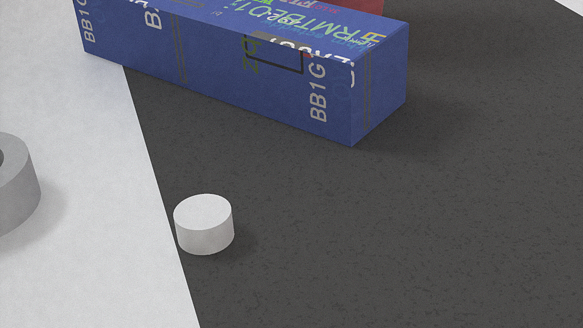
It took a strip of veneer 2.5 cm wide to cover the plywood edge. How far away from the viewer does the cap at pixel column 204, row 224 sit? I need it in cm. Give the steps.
Actual span ≈ 1.9 cm
Edge pixels: (175, 228), (232, 221)
Apparent span = √((232 - 175)² + (228 - 221)²) = 57 px
Focal length ≈ 710 px
Distance = focal length × actual span / apparent span = 710 × 1.9 / 57 = 23.7 cm
